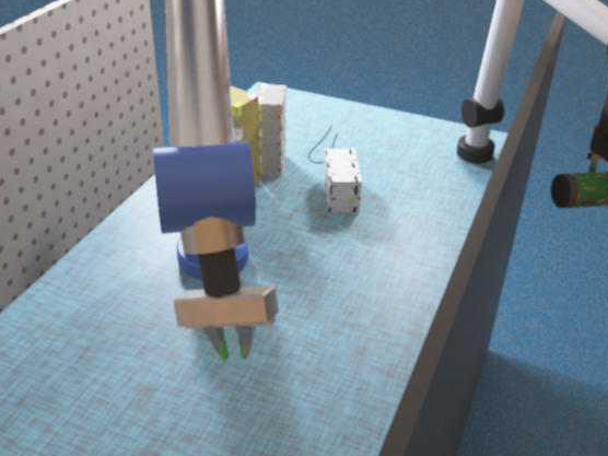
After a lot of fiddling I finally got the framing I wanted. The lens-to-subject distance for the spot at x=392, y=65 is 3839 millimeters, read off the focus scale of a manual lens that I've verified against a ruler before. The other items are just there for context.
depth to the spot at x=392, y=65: 3839 millimeters
